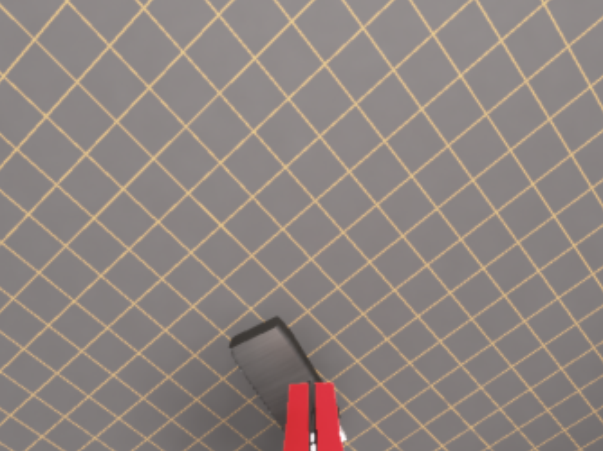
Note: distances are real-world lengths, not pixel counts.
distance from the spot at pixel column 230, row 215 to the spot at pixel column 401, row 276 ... 5.3 cm.
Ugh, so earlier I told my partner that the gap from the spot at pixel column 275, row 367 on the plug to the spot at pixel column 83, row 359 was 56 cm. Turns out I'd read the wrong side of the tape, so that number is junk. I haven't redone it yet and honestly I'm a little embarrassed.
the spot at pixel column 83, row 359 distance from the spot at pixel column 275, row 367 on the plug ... 6.1 cm.
